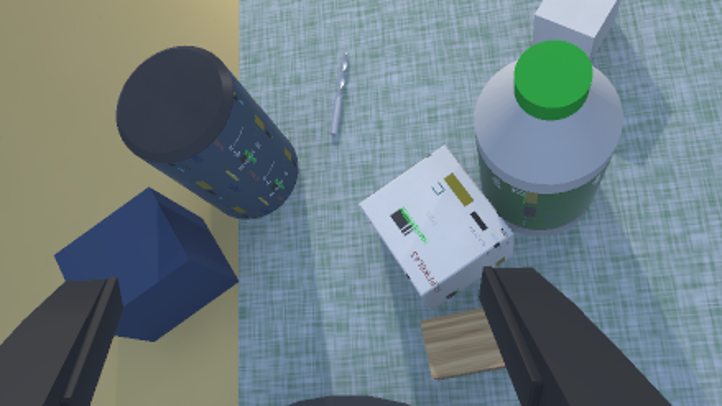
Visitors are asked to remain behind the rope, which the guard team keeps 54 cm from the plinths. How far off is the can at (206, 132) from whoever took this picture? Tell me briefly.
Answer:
32.1 cm, roughly.
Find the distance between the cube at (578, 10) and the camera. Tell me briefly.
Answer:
Somewhere near 39 cm.
